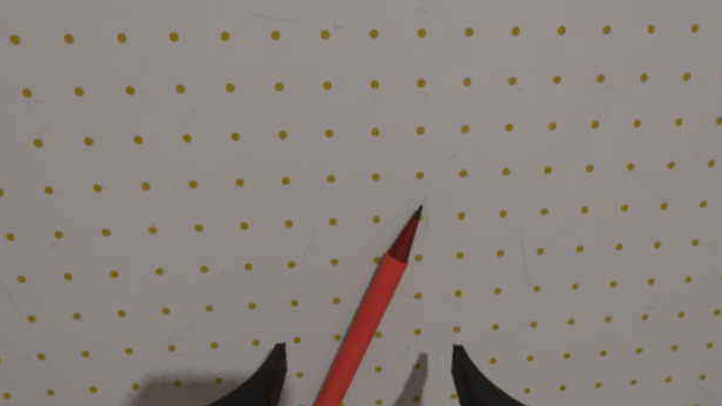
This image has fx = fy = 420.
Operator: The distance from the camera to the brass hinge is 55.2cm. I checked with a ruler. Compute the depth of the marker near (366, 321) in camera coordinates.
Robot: 18.3cm
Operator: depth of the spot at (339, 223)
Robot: 18.2cm
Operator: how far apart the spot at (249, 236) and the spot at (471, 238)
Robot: 9.8cm
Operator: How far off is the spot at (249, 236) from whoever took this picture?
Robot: 18cm
